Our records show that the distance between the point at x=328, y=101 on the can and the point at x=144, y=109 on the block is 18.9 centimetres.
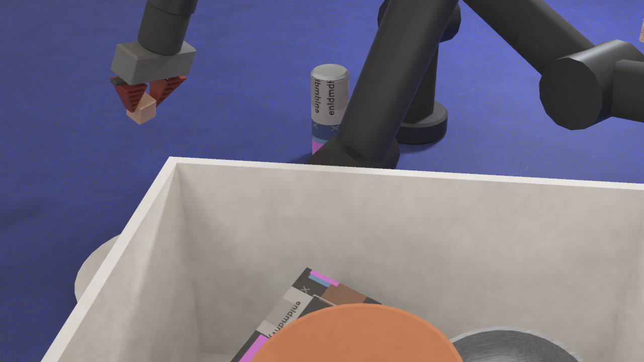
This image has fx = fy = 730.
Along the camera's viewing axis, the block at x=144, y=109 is 73.6 centimetres out.
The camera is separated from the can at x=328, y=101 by 76.4 centimetres.
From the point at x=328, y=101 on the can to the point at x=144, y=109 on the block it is 18.9 centimetres.
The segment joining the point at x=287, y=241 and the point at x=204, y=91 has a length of 52.8 centimetres.
